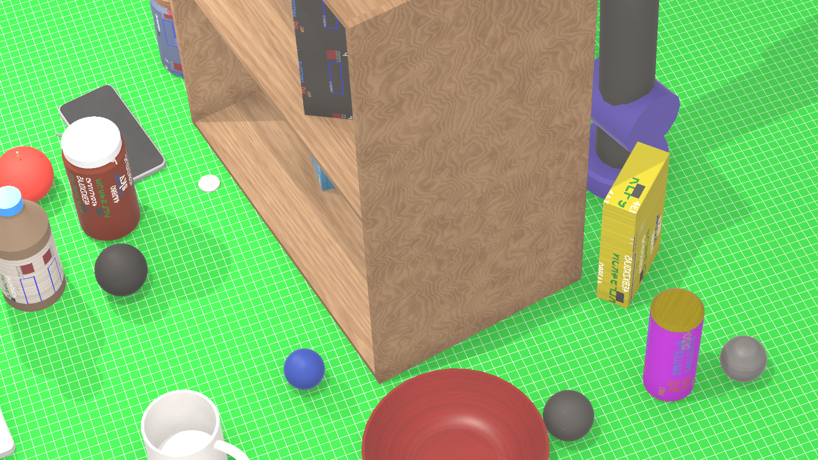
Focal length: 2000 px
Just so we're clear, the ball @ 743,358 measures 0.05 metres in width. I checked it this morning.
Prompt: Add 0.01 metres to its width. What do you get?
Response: 0.06 metres

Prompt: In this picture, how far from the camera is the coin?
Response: 2.39 metres

